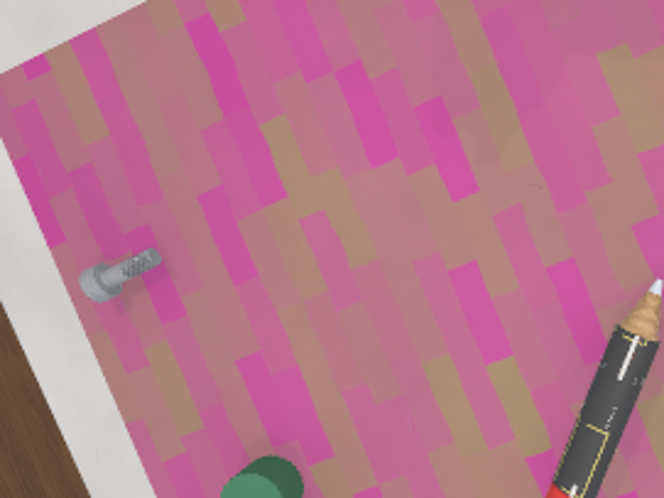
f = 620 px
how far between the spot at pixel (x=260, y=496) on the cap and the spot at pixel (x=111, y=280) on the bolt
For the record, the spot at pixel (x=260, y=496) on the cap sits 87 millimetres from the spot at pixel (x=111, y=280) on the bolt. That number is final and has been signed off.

87 millimetres

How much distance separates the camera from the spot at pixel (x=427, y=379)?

approximately 205 millimetres

